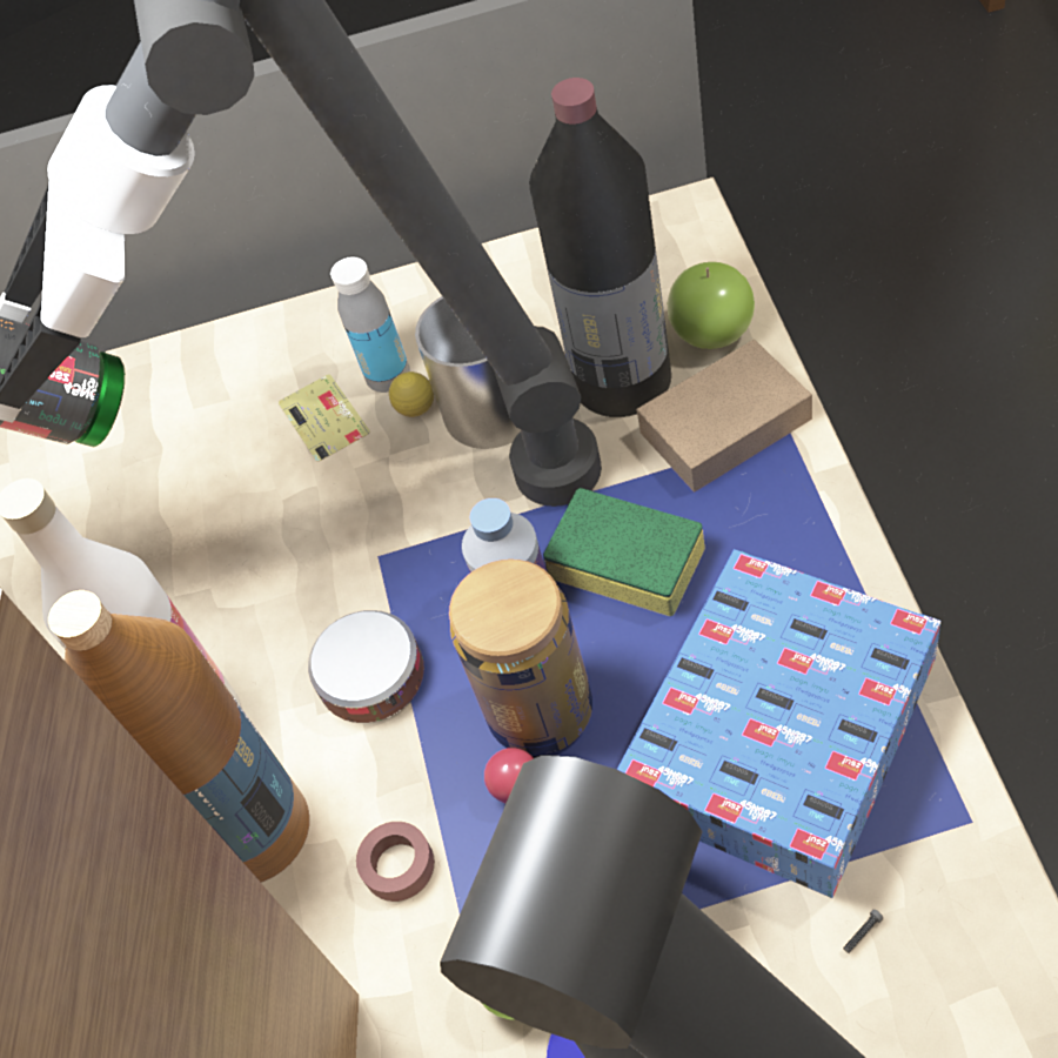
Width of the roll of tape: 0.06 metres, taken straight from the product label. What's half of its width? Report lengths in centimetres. 3 cm
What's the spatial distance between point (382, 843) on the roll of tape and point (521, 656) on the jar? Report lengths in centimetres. 22.4 cm
